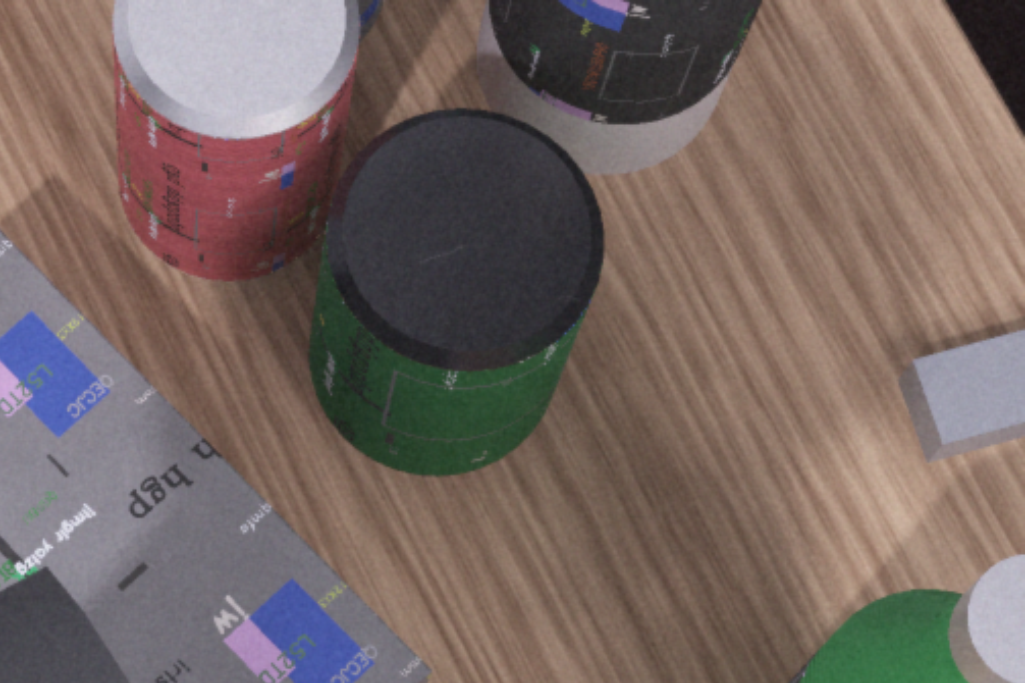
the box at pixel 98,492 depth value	33.9 inches
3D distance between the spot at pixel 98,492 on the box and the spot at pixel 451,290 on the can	4.5 inches
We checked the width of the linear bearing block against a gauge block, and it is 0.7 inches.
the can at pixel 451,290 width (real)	2.7 inches
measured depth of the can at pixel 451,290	32.5 inches
